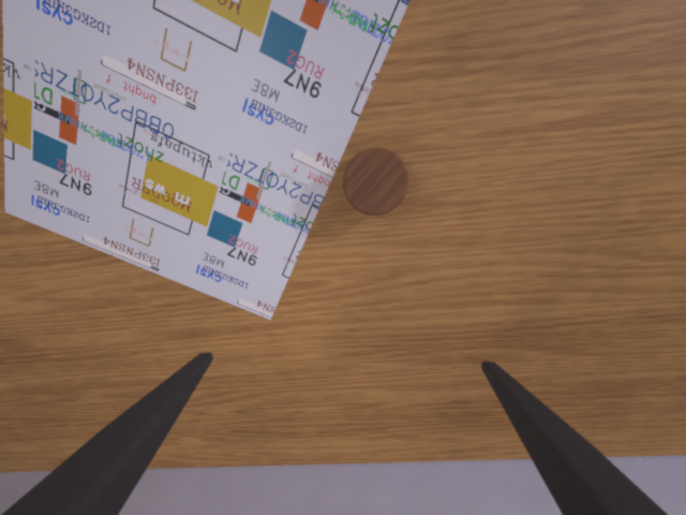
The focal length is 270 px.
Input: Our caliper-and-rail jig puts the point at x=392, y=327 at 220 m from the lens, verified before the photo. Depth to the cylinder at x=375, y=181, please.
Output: 162 mm
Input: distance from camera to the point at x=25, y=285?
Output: 223 mm
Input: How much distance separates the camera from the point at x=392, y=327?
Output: That 220 m doesn't fit this picture. I'd estimate 223 mm.
